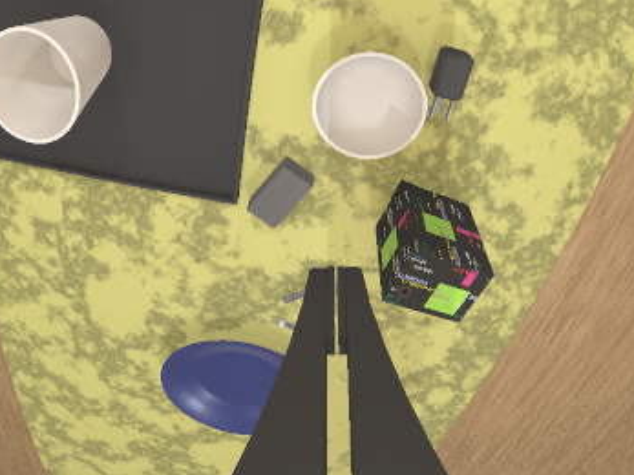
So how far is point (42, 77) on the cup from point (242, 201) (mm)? 199
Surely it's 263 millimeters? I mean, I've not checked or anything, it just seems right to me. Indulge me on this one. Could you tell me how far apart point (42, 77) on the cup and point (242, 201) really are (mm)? 199
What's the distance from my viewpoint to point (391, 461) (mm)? 78
